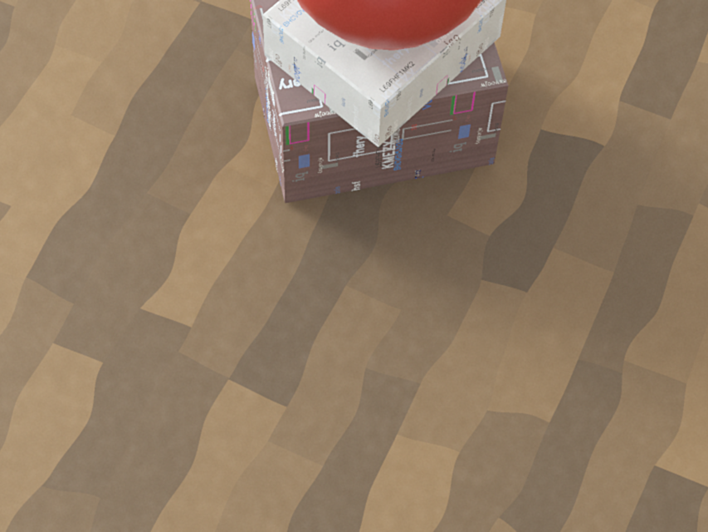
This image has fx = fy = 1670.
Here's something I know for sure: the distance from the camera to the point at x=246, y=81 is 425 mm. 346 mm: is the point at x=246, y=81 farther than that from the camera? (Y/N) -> Y
